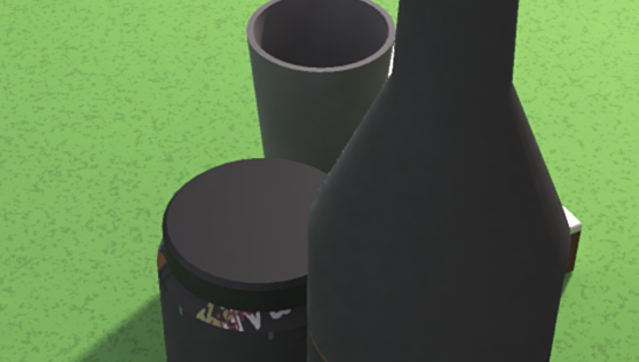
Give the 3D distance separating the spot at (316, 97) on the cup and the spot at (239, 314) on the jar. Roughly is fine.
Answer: 0.14 m
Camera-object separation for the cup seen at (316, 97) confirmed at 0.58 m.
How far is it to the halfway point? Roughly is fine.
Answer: 0.29 m
